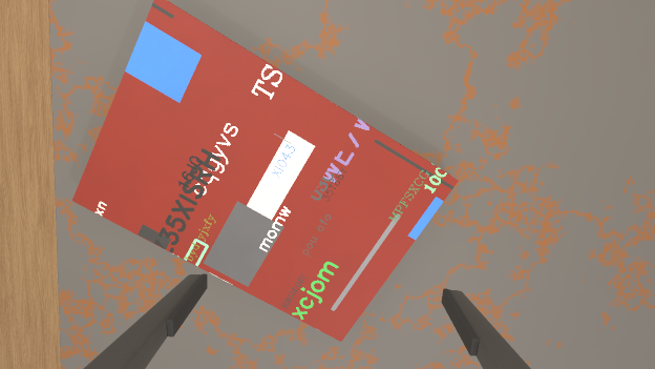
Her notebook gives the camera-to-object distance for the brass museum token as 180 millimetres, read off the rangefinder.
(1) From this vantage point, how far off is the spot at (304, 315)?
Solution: Approximately 223 millimetres
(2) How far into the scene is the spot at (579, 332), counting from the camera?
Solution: Approximately 237 millimetres
